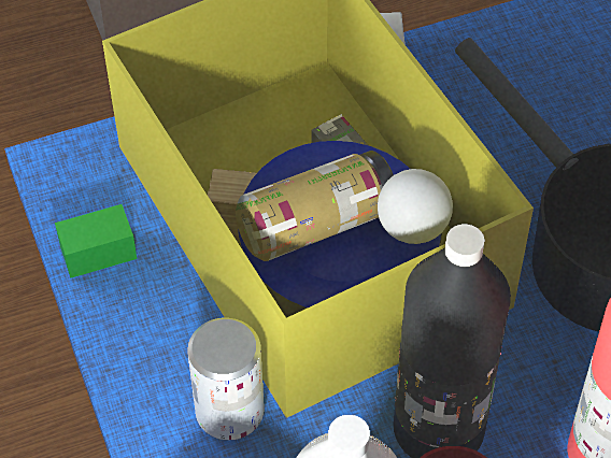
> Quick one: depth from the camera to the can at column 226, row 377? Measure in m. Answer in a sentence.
The distance from the camera to the can at column 226, row 377 is 1.39 metres.
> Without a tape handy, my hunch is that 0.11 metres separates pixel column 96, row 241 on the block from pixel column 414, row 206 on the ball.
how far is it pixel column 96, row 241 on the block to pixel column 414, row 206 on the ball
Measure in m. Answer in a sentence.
The direct distance between pixel column 96, row 241 on the block and pixel column 414, row 206 on the ball works out to 0.33 metres.
